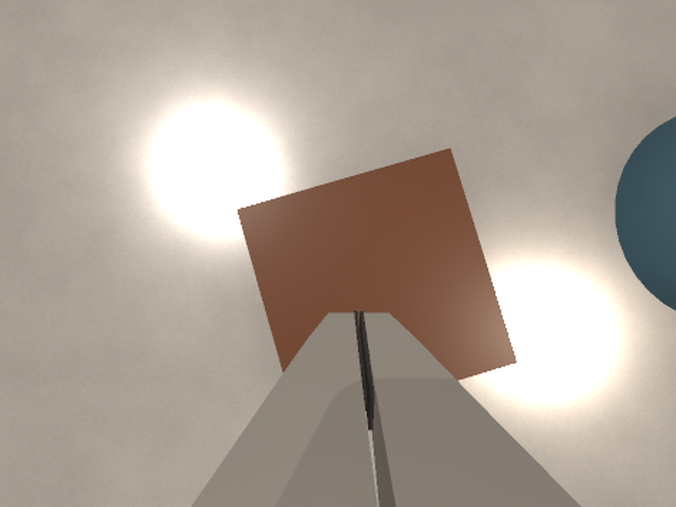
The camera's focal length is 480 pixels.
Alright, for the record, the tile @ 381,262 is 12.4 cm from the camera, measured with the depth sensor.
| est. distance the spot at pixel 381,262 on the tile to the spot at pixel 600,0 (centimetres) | 9.9 |
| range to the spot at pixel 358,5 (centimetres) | 13.7 |
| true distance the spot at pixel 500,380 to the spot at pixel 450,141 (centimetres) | 6.7 |
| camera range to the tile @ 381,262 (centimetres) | 12.4 |
